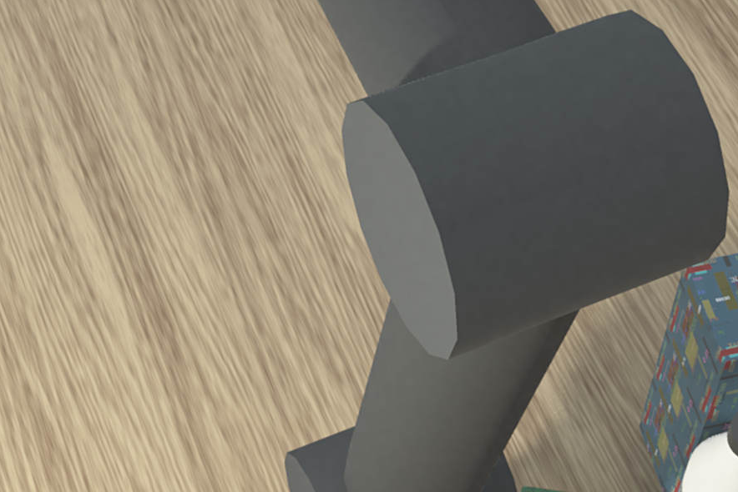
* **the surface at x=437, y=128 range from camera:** 23 inches
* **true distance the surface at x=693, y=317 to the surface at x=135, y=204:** 18.6 inches
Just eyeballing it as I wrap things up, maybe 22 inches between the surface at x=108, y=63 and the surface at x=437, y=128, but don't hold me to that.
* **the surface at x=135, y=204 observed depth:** 53.5 inches
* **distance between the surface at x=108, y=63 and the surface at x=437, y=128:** 35.2 inches
